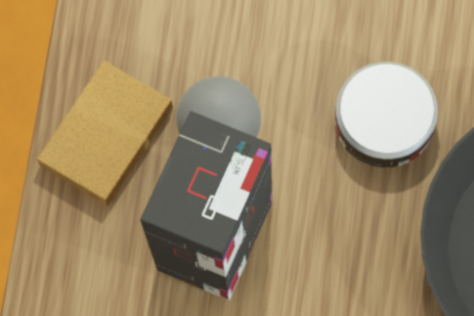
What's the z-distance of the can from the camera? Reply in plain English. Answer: Maybe 4.3 feet.
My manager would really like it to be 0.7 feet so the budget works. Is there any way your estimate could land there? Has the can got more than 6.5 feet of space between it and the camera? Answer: No.
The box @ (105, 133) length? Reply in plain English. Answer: My estimate is 0.3 feet.
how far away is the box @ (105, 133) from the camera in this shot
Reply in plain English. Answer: It's 4.3 feet away.
